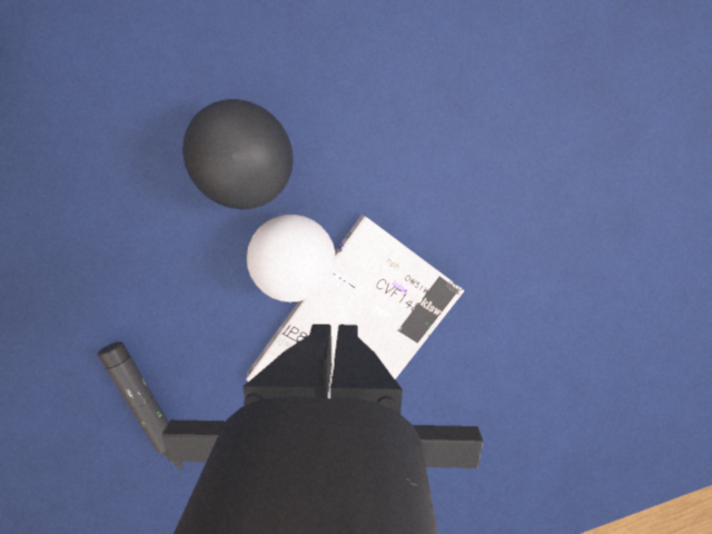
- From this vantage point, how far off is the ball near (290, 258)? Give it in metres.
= 0.245
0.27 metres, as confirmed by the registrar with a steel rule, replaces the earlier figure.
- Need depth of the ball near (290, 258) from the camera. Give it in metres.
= 0.27
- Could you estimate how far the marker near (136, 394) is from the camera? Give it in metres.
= 0.328
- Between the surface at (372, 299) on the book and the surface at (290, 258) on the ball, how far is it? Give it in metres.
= 0.117
